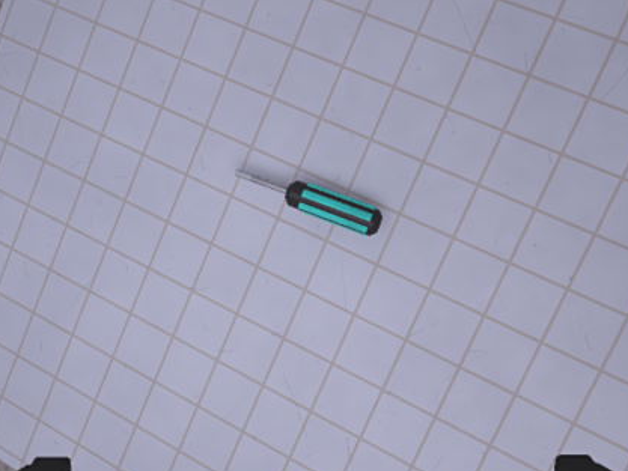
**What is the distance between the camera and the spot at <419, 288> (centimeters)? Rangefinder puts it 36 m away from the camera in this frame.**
I think there's been a mix-up: it looks like 36.3 cm, not 36 m.

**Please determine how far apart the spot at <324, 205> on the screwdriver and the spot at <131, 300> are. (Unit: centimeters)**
14.1 cm

